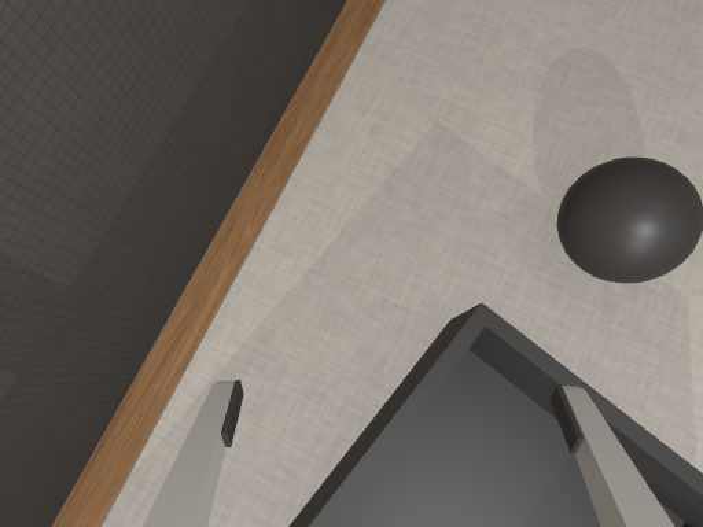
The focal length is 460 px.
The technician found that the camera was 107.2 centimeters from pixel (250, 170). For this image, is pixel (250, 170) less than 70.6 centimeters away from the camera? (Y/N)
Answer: N
